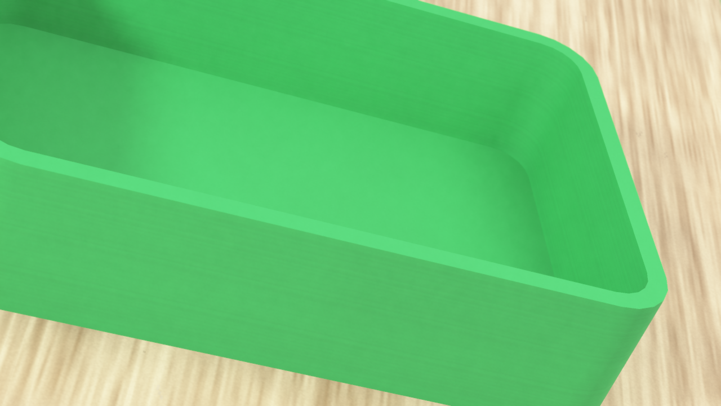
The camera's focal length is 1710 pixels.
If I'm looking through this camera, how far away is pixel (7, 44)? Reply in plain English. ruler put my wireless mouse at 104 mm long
Pixel (7, 44) has a depth from the camera of 501 mm.

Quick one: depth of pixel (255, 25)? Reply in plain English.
The z-distance from the camera to pixel (255, 25) is 518 mm.

